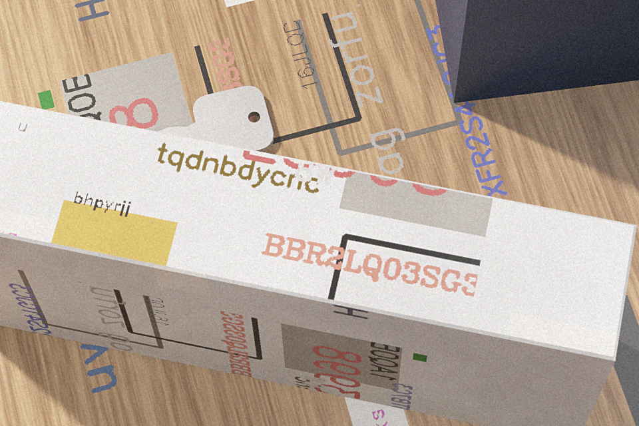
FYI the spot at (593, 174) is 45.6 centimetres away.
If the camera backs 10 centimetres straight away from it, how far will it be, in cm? 55.6 centimetres.
